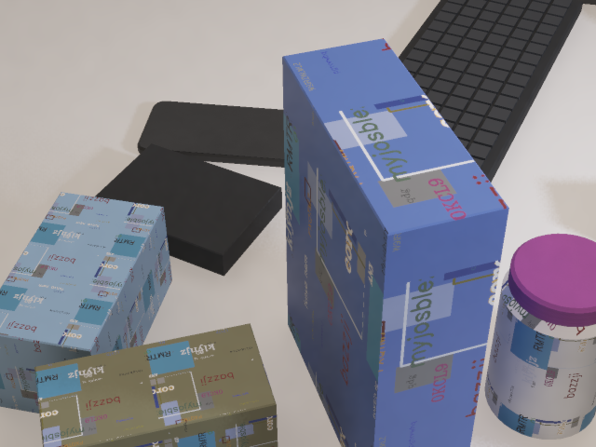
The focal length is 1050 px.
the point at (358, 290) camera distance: 53.3 cm
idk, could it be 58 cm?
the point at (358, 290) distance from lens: 53.3 cm
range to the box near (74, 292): 64.9 cm
